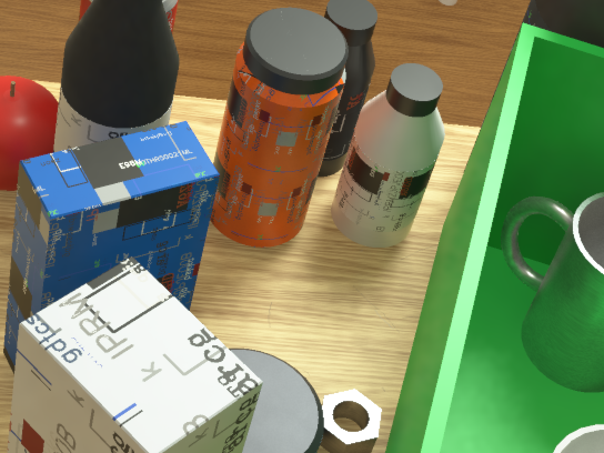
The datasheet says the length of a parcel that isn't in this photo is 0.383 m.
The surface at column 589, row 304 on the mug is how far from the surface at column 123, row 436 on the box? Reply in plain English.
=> I get 0.316 m.
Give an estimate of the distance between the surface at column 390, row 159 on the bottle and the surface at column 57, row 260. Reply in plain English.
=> Estimated: 0.232 m.
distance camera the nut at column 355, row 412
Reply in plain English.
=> Roughly 0.891 m from the viewpoint.
